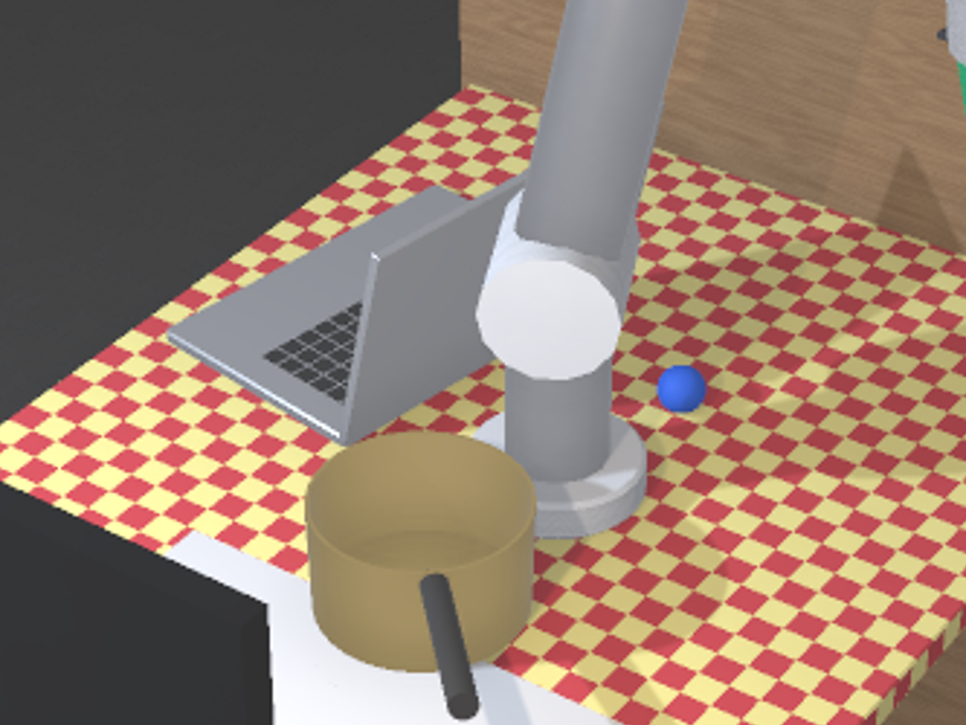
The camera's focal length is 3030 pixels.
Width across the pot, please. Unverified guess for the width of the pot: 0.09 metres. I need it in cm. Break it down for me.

Distance from the camera ≈ 220.0 cm
Edge pixels: (311, 575), (532, 575)
Apparent size = 532 − 311 = 221 px
Real size = distance from the camera × apparent size ÷ focal length = 220.0 × 221 ÷ 3030 = 16.0 cm
